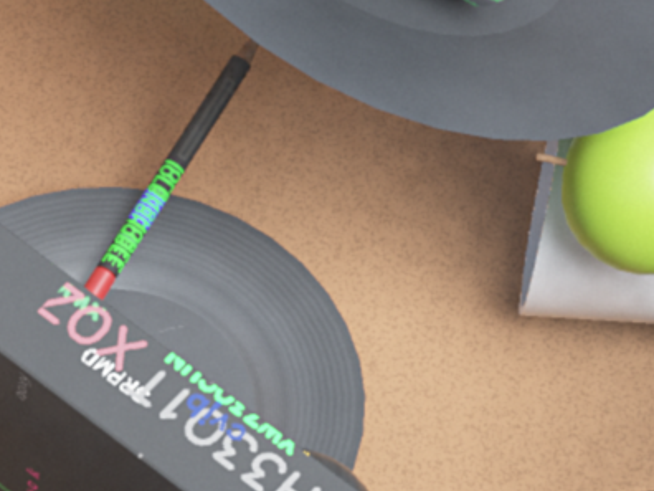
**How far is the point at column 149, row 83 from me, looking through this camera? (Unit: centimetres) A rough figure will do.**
131 centimeters

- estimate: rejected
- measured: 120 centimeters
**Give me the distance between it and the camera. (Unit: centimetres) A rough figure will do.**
120 centimeters

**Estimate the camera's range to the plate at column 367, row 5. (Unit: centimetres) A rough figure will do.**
104 centimeters

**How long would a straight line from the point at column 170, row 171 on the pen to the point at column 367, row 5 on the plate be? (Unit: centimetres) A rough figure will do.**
13 centimeters

